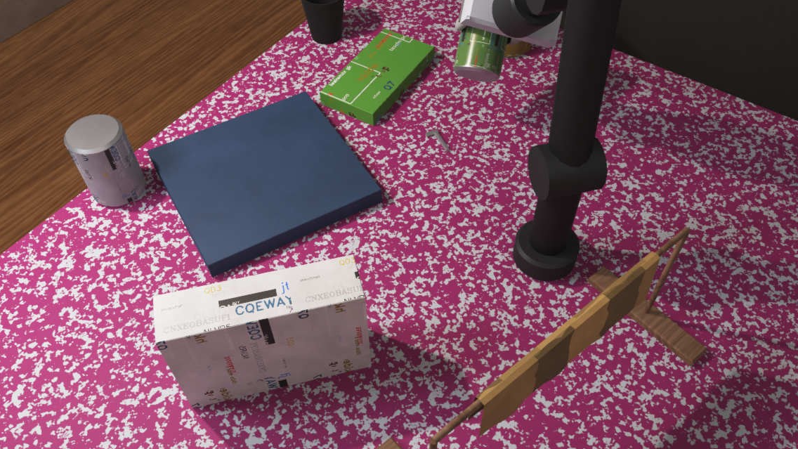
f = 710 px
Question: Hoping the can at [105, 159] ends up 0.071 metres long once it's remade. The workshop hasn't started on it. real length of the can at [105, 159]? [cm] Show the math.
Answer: Distance ≈ 95.1 cm
Edge pixels: (84, 117), (127, 203)
Span in the image = √((127 − 84)² + (203 − 117)²) = 96 px
Real span = distance × span in the image ÷ focal length = 95.1 × 96 ÷ 710 = 12.9 cm
